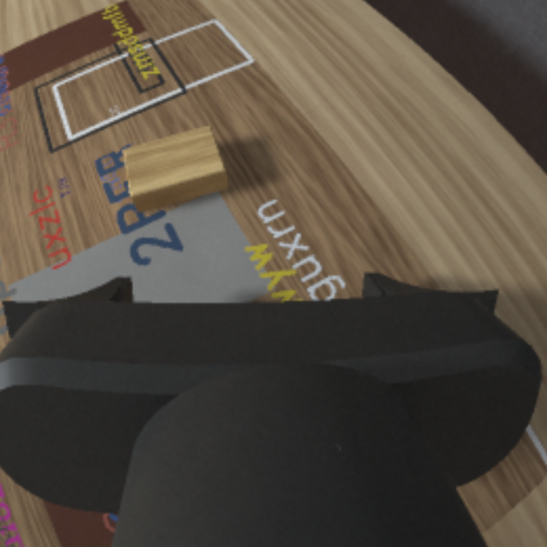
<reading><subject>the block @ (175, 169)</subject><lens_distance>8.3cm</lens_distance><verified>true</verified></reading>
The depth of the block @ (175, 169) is 8.3cm.
